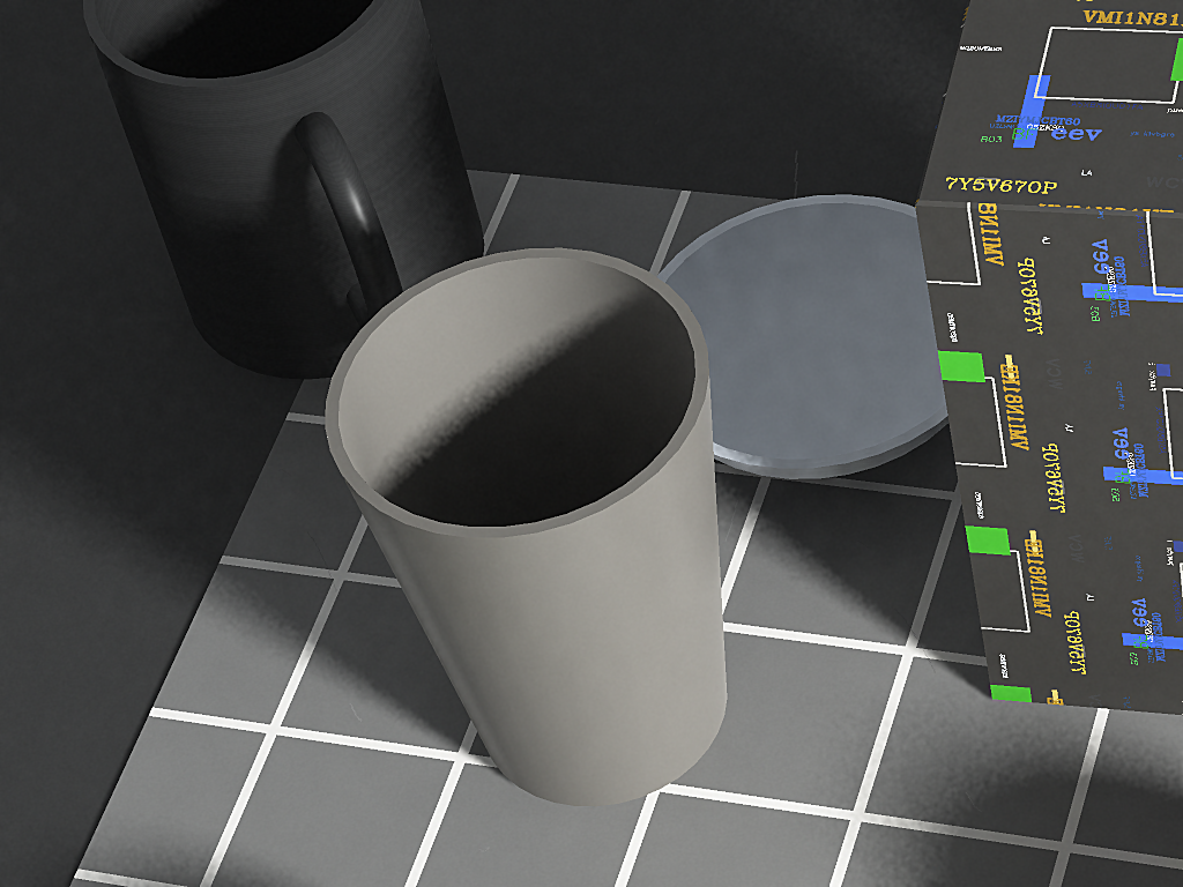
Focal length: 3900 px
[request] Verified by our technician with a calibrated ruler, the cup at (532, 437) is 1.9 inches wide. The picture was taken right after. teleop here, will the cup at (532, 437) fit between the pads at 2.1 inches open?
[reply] yep
